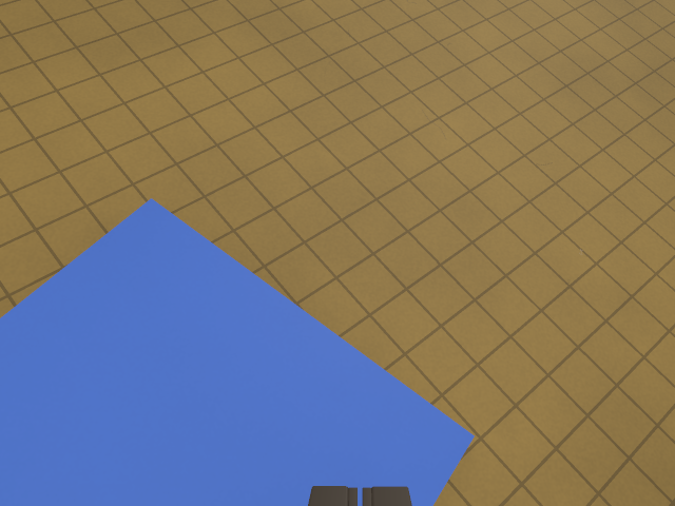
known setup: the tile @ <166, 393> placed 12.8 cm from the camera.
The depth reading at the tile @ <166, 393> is 12.8 cm.
